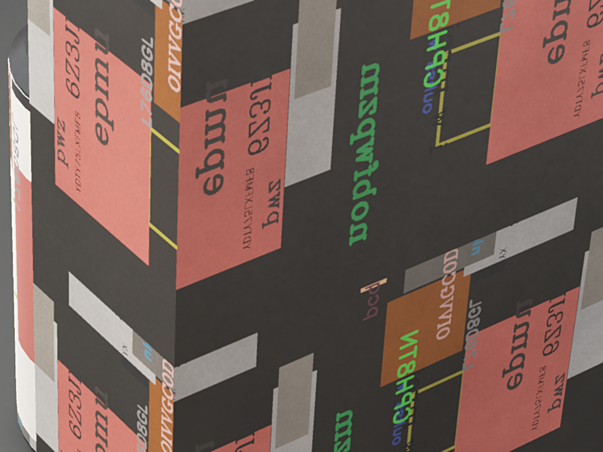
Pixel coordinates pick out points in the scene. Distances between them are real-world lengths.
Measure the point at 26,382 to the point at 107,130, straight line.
Around 183 millimetres.
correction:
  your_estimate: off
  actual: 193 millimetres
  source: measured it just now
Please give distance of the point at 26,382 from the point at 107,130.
You said it's 193 millimetres.
